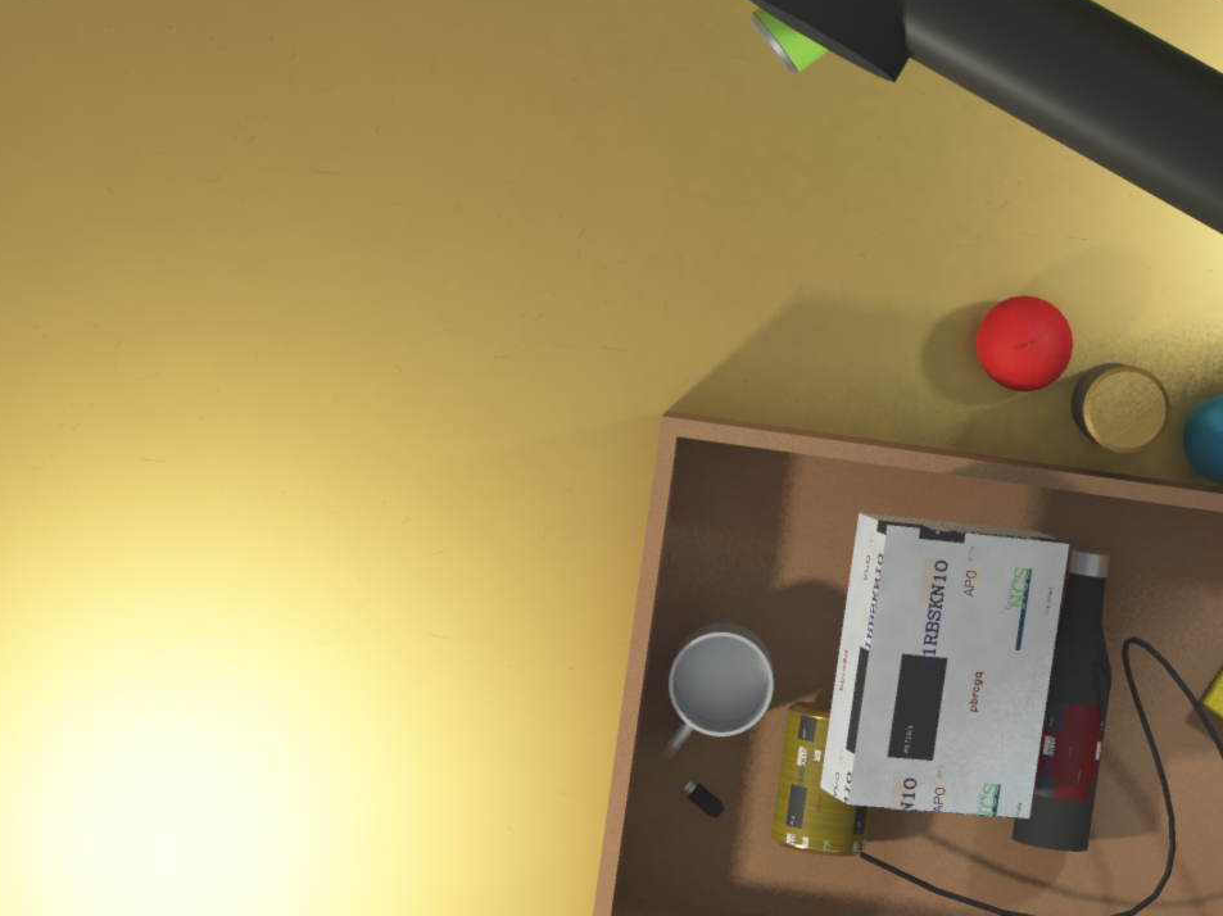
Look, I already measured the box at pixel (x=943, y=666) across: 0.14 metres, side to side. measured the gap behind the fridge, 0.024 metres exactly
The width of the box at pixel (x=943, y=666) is 0.14 metres.
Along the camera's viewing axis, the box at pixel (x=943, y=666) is 2.36 metres out.
